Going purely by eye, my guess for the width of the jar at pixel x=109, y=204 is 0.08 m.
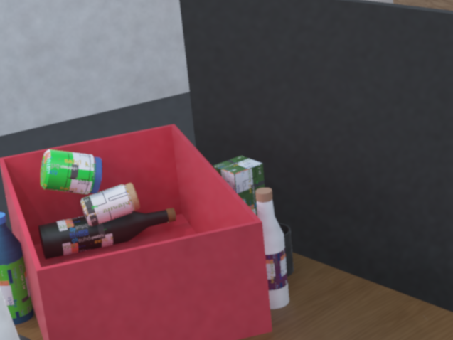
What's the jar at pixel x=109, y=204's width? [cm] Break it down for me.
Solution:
Distance from the camera ≈ 226.1 cm
Edge pixels: (105, 190), (115, 218)
Size in the image = √((115 − 105)² + (218 − 190)²) = 30 px
Focal length ≈ 1060 px
Actual size = distance from the camera × size in the image / focal length = 226.1 × 30 / 1060 = 6.4 cm
